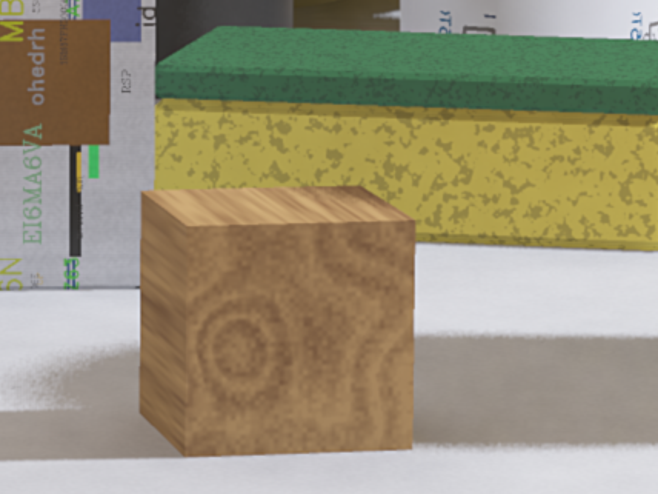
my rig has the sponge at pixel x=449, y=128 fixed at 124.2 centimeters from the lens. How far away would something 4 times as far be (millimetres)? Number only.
4968
